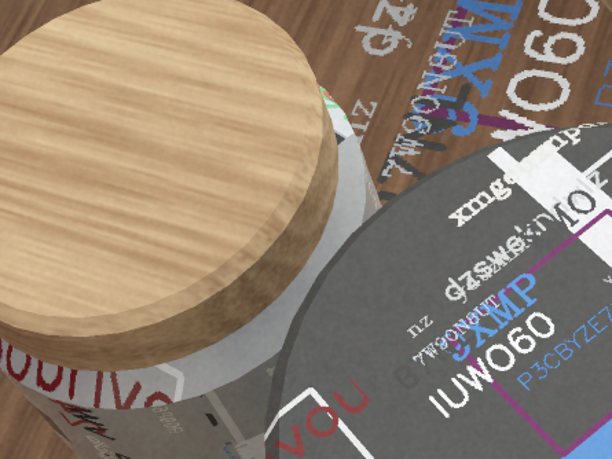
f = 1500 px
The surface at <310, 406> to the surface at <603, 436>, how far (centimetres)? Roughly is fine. The distance is about 3 cm.
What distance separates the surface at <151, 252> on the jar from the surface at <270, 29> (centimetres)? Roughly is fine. Looks like 4 cm.
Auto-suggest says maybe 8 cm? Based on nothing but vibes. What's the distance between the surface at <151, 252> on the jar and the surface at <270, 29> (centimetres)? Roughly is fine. It comes to 4 cm.
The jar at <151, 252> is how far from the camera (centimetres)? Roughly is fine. Somewhere near 21 cm.
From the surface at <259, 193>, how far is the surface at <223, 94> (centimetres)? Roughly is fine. That's roughly 2 cm.
